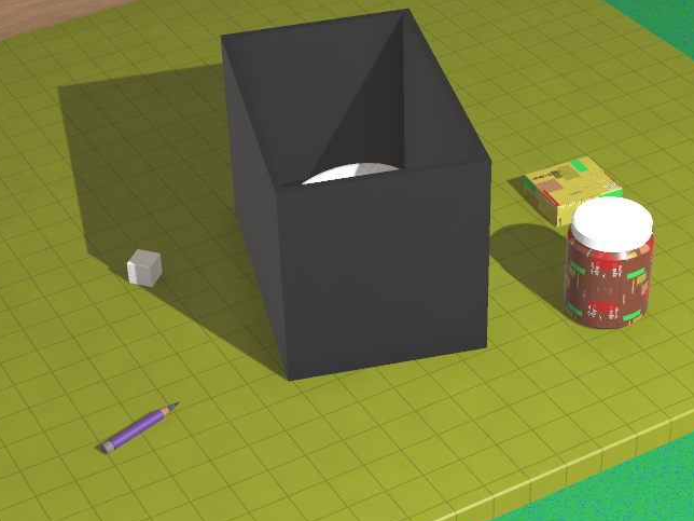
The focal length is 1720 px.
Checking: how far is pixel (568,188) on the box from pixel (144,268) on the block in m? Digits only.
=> 0.47
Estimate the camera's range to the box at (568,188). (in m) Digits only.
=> 1.87
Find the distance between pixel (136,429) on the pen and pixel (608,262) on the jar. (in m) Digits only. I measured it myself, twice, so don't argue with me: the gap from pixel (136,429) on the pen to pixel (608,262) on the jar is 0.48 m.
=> 0.48
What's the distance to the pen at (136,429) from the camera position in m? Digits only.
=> 1.61
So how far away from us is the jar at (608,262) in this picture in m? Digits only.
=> 1.67
